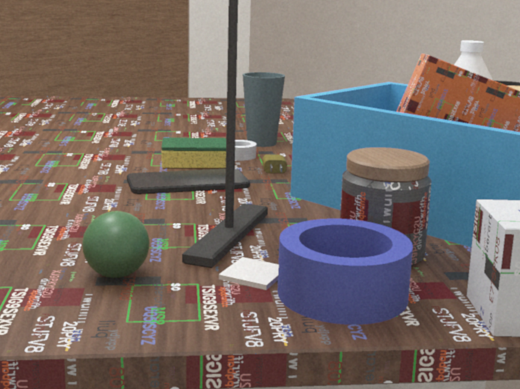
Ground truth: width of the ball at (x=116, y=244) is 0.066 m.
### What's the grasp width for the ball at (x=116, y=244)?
0.066 m.

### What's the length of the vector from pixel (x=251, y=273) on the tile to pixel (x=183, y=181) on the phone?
Roughly 0.346 m.

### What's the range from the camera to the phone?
Roughly 1.09 m.

